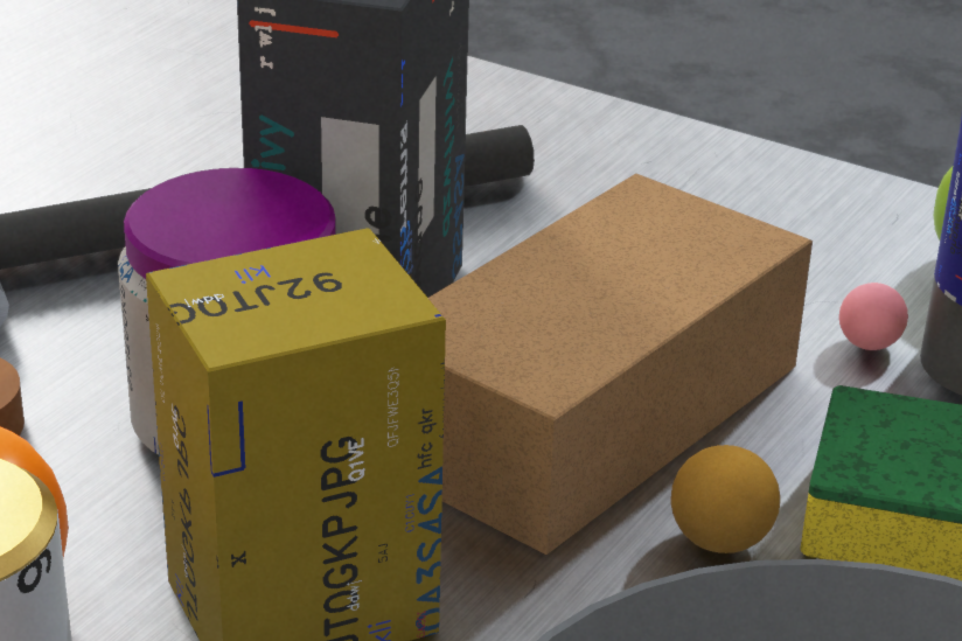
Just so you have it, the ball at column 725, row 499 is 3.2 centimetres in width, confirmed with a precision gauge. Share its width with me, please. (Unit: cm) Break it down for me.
True size = 3.2 cm (from the question)
Answer: 3.2 cm
